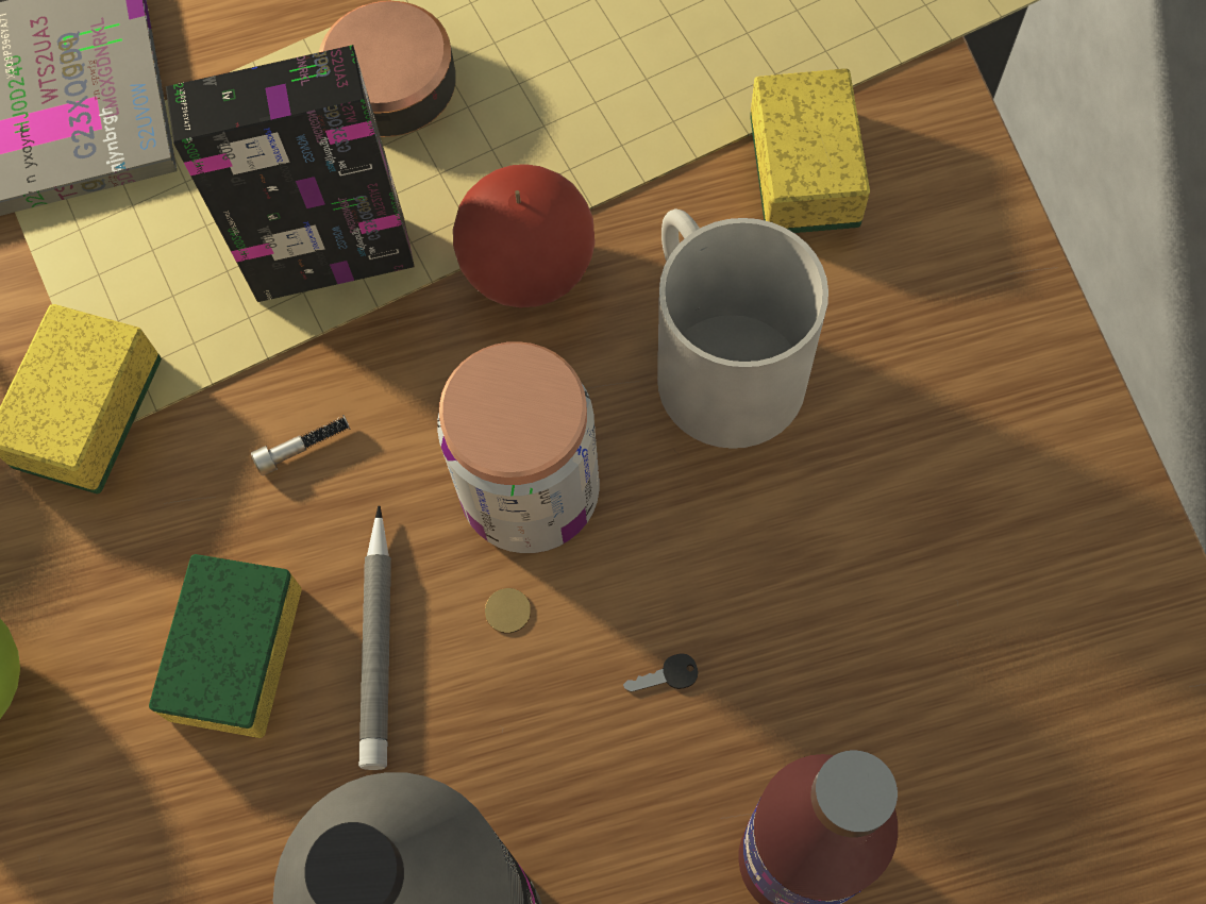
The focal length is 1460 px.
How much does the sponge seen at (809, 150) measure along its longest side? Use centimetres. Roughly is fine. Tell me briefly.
The span of the sponge seen at (809, 150) along its longest direction is 10 cm.

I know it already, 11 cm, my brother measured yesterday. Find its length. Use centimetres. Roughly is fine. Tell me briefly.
Along its longest axis, the sponge seen at (809, 150) measures 11 cm.

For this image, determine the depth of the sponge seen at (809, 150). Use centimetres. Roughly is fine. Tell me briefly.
Along the camera's viewing axis, the sponge seen at (809, 150) is 99 cm out.

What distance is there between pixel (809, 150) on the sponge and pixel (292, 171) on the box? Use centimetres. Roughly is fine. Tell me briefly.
Between pixel (809, 150) on the sponge and pixel (292, 171) on the box, the distance is 35 cm.

